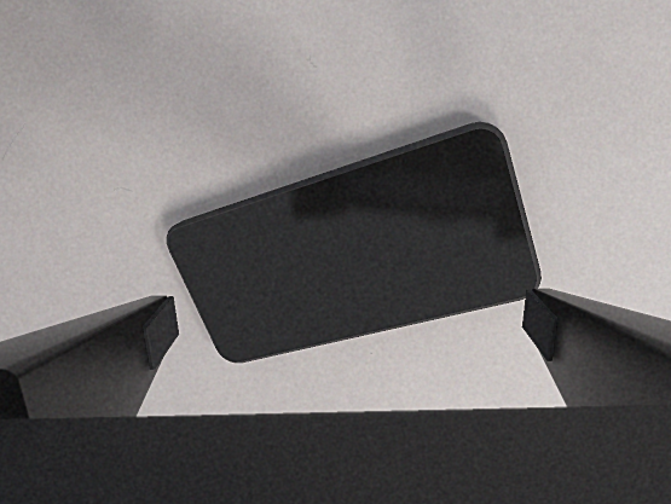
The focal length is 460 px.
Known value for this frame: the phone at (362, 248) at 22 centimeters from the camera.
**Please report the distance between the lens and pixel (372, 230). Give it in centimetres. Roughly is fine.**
22 centimeters

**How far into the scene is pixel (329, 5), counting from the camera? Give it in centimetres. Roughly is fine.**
20 centimeters

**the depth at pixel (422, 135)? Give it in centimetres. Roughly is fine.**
21 centimeters

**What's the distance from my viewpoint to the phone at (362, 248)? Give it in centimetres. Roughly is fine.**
22 centimeters

